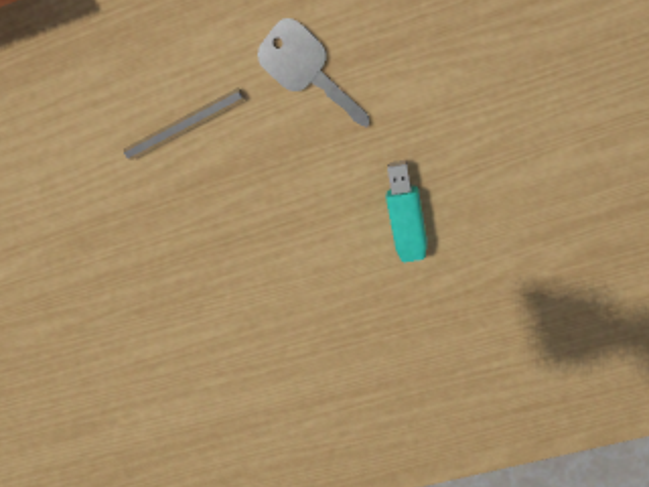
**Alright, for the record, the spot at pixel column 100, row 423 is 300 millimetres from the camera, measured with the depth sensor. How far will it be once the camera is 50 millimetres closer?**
That comes to 250 millimetres.

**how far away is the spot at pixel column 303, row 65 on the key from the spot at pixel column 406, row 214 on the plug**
Straight line: 59 millimetres.

